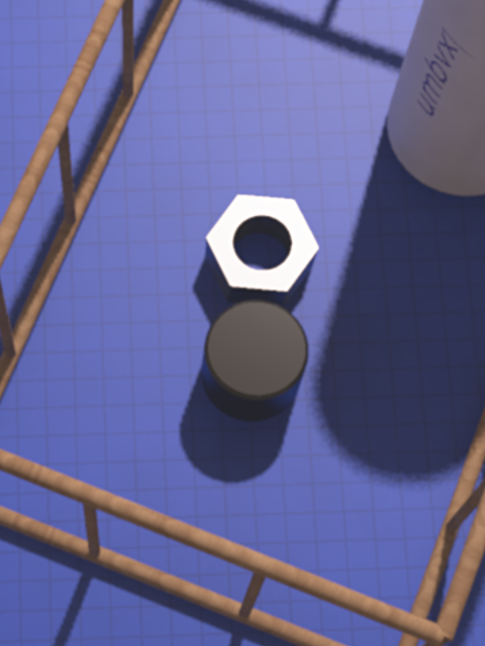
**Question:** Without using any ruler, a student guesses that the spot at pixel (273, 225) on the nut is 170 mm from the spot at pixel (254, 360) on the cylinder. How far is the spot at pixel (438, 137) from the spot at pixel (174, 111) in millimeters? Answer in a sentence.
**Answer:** The spot at pixel (438, 137) and the spot at pixel (174, 111) are 97 mm apart.

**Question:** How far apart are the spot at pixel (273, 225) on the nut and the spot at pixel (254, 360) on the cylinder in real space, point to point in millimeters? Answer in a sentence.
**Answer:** The vector from the spot at pixel (273, 225) on the nut to the spot at pixel (254, 360) on the cylinder has a length of 57 mm.

